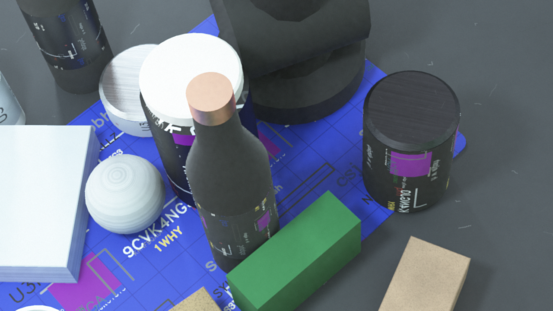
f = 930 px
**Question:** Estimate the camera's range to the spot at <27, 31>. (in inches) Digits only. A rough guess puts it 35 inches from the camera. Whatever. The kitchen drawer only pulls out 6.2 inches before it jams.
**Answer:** 36.1

